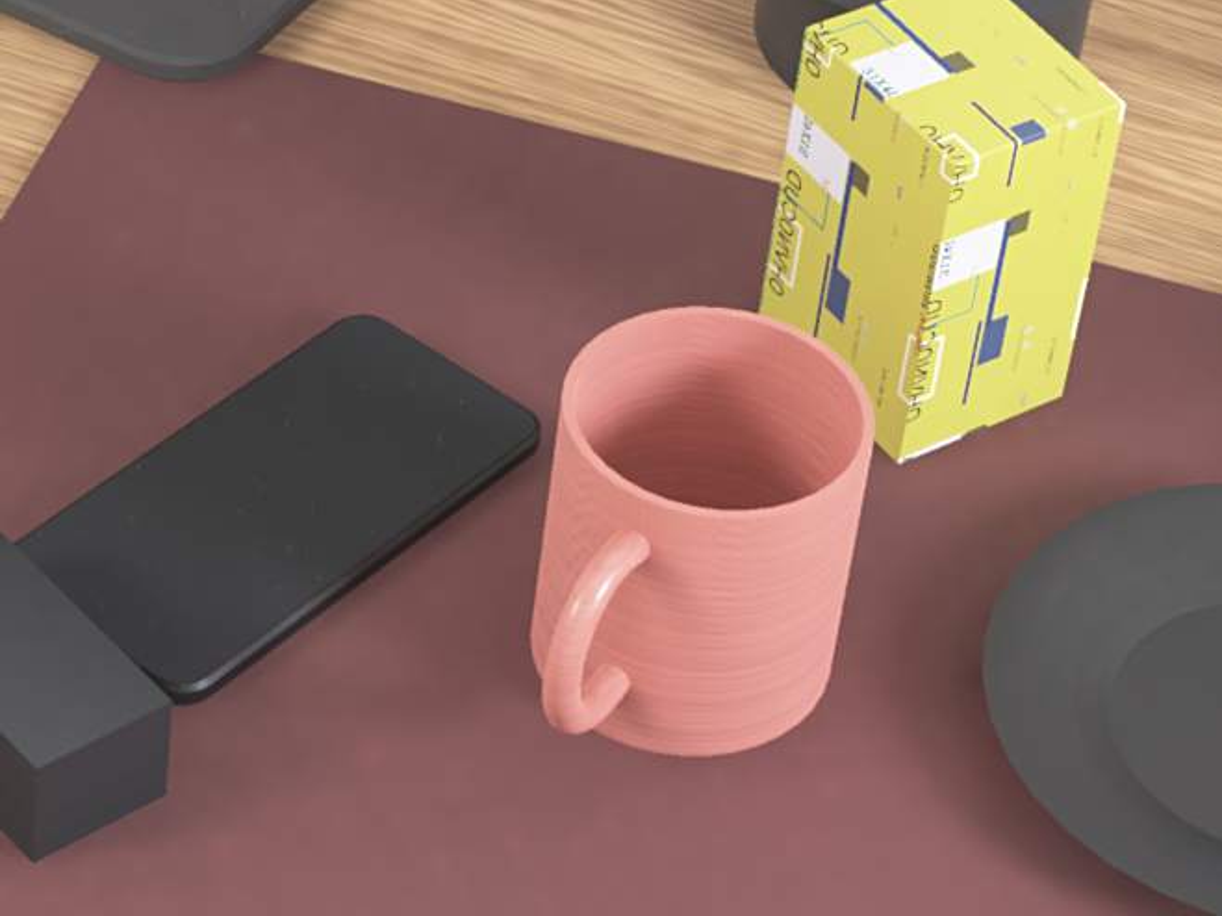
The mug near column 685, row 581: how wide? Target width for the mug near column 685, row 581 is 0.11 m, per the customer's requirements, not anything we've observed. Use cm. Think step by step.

Depth ~ 125.6 cm
Opposite edges: (547, 509), (852, 553)
Apparent size = sqrt((852 - 547)**2 + (553 - 509)**2) = 308 px
Focal length ~ 4630 px
True size = depth * apparent size / focal length = 125.6 * 308 / 4630 = 8.4 cm
